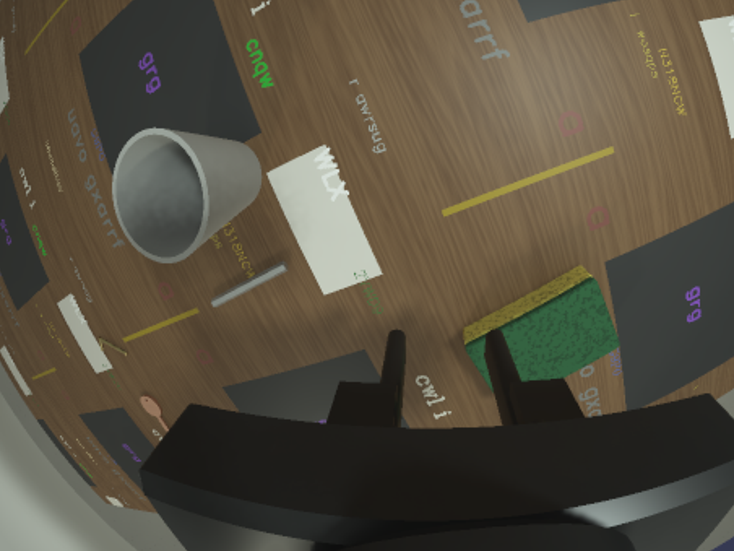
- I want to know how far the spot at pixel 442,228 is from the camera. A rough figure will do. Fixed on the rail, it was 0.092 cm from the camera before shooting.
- 0.092 cm can't be right. It looks like about 22 cm.
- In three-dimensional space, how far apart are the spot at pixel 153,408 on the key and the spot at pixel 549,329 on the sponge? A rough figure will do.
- 38 cm
